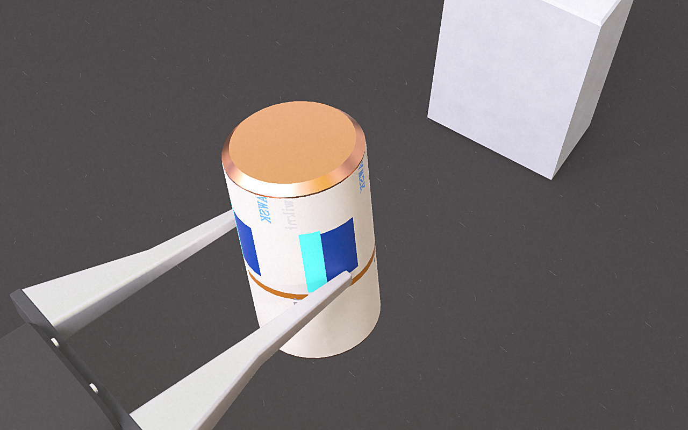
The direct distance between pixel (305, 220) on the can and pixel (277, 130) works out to 4.6 centimeters.
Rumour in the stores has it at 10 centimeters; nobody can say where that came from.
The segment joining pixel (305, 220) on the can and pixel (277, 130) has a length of 4.6 centimeters.
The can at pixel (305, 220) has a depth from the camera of 43.2 centimeters.
